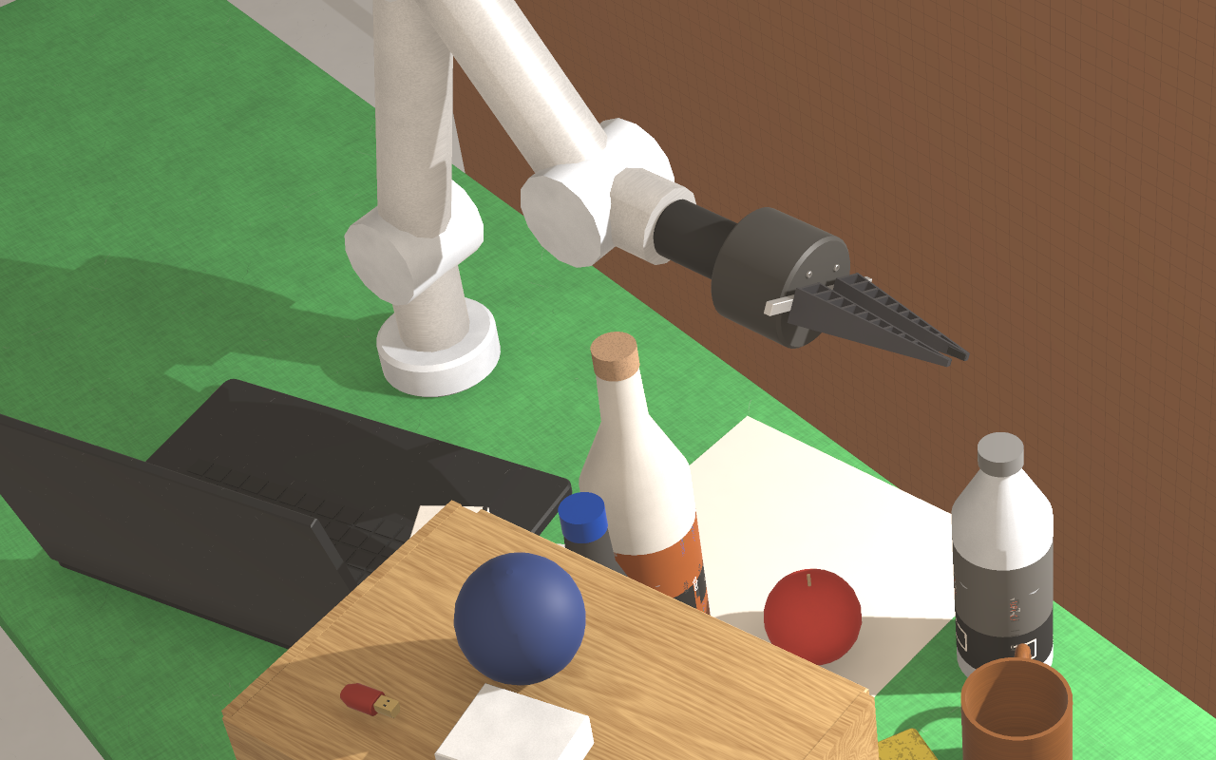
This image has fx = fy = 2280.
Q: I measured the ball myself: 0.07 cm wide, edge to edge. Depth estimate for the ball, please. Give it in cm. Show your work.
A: 0.07 cm can't be right, so I'll go by the picture.
Physical size ~ 7.2 cm
Opposite edges: (473, 665), (567, 571)
Apparent size = sqrt((567 - 473)**2 + (665 - 571)**2) = 133 px
Distance from the camera = focal length * physical size / apparent size = 2280 * 7.2 / 133 = 123.4 cm
